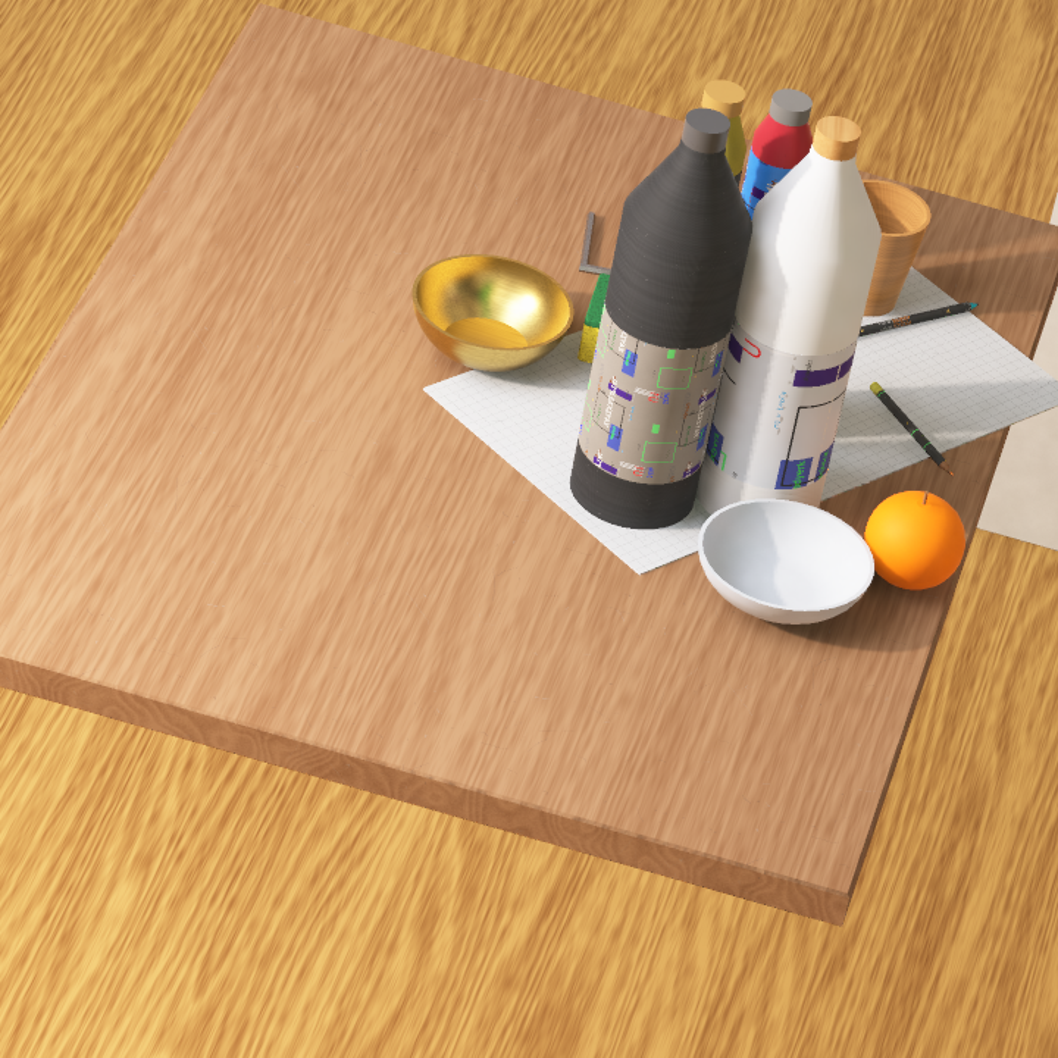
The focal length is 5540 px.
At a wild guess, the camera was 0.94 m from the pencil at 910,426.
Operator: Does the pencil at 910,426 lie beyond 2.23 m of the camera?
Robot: yes
